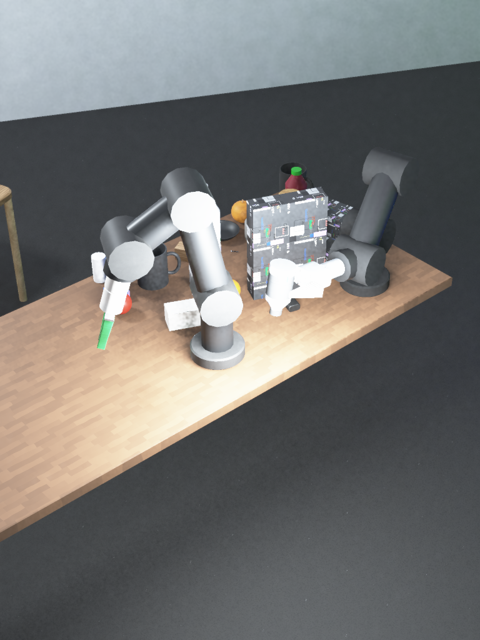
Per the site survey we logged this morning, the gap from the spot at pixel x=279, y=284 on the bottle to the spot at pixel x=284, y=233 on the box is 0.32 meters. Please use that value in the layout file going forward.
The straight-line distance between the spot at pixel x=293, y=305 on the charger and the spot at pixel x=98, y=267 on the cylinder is 0.54 meters.
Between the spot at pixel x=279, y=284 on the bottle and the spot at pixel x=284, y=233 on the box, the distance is 0.32 meters.
